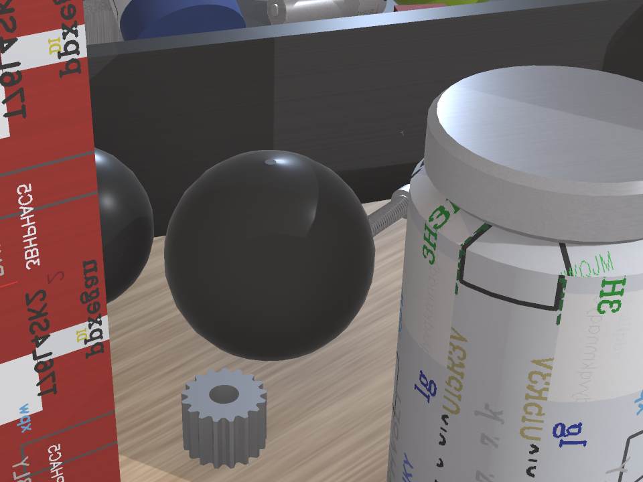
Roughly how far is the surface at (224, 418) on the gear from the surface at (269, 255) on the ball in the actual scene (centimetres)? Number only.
4.8

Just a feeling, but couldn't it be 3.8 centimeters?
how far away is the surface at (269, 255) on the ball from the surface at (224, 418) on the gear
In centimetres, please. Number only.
4.8

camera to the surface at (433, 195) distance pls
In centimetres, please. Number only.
27

